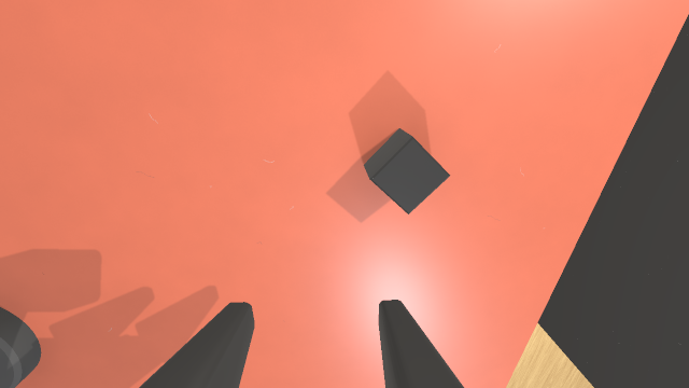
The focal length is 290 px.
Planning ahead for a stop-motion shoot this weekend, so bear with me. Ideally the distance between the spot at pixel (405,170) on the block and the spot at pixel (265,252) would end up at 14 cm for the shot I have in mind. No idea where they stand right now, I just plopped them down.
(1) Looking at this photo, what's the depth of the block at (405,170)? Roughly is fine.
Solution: 17 cm
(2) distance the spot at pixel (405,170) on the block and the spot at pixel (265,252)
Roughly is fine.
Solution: 13 cm
